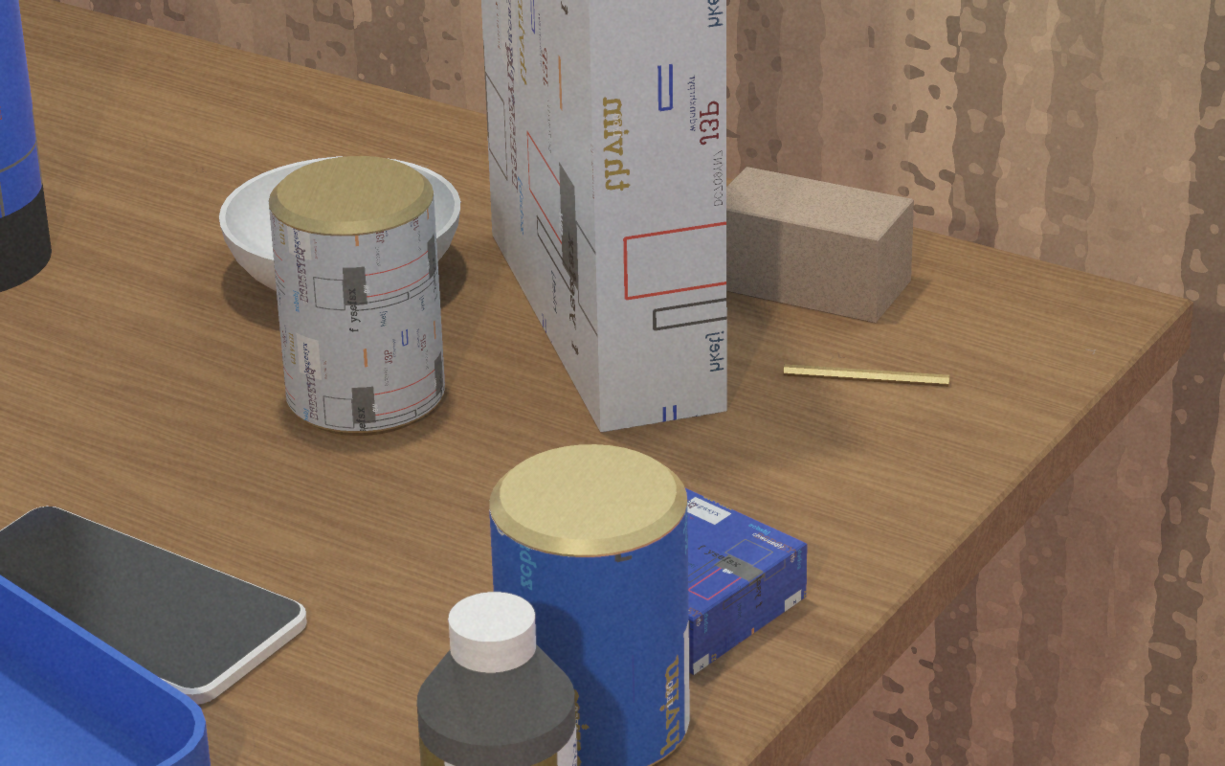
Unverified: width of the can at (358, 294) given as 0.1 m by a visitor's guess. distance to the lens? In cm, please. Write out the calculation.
Real size ≈ 7.2 cm
Endpoints: (278, 300), (438, 291)
Apparent size = √((438 − 278)² + (300 − 291)²) = 160 px
Focal length ≈ 2920 px
Depth = focal length × real size / apparent size = 2920 × 7.2 / 160 = 131.4 cm
